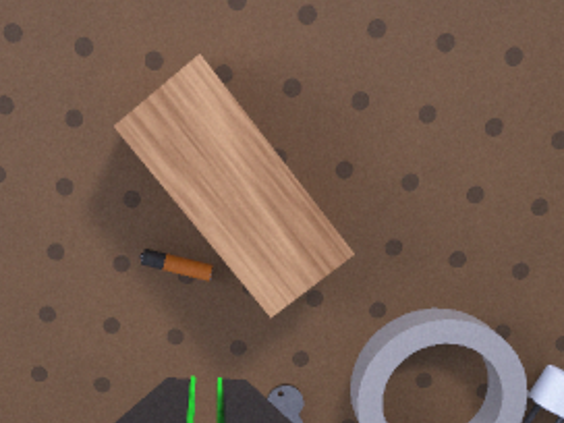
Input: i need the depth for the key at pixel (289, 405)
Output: around 470 millimetres
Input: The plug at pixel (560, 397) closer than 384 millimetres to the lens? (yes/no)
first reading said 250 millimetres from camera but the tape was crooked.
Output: no
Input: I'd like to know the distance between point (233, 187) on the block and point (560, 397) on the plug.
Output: around 253 millimetres
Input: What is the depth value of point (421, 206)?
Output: around 461 millimetres
